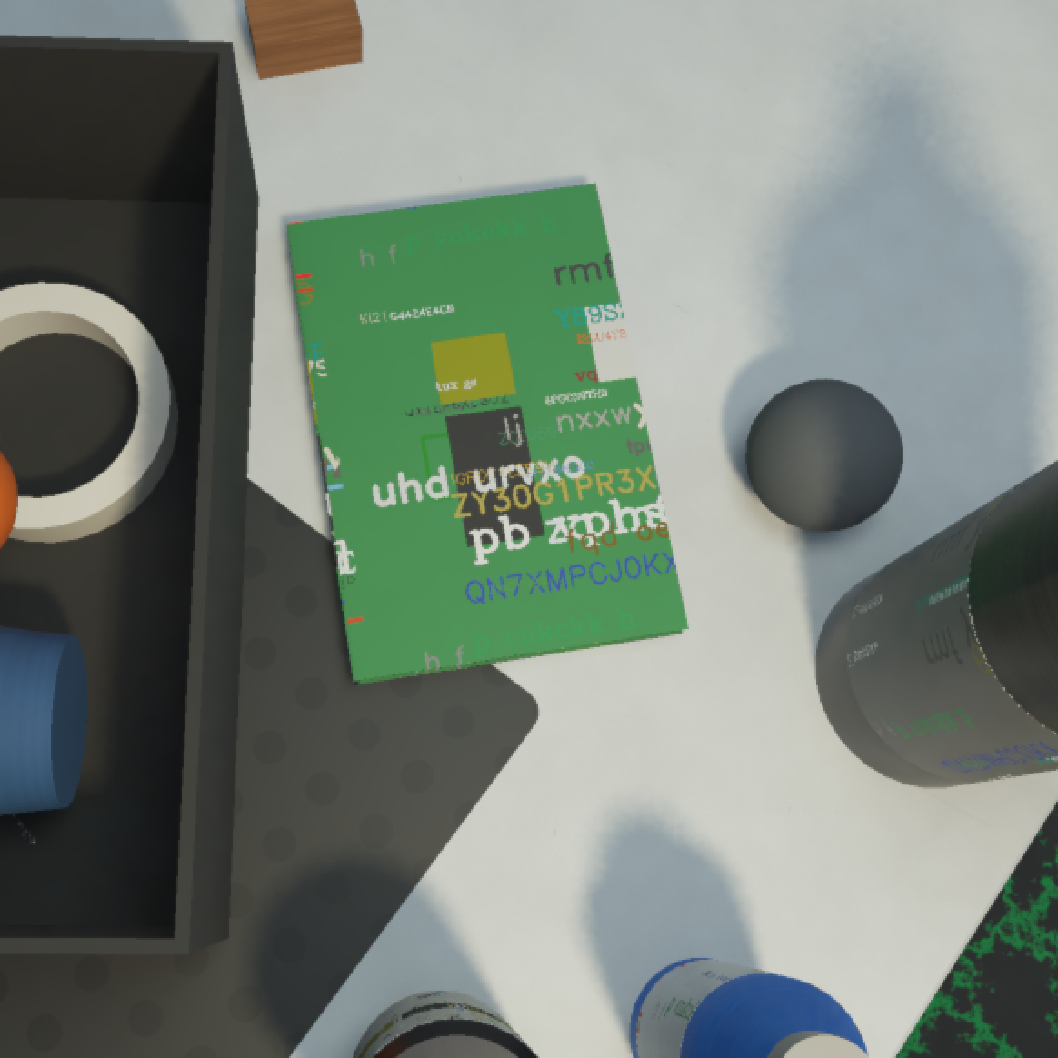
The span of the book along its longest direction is 19cm.
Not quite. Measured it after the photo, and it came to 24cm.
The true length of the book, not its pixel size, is 24cm.
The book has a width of 16cm.
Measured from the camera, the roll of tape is 71cm away.
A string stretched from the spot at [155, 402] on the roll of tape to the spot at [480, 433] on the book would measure 16cm.
